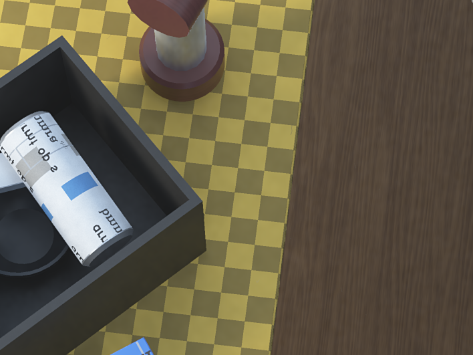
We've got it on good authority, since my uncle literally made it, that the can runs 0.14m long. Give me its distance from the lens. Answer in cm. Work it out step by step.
Actual span = 14.0 cm (your figure)
Edge pixels: (18, 121), (113, 254)
Apparent span = sqrt((113 - 18)**2 + (254 - 121)**2) = 163 px
Focal length ~ 1880 px
Distance from the camera = focal length * actual span / apparent span = 1880 * 14.0 / 163 = 161.5 cm
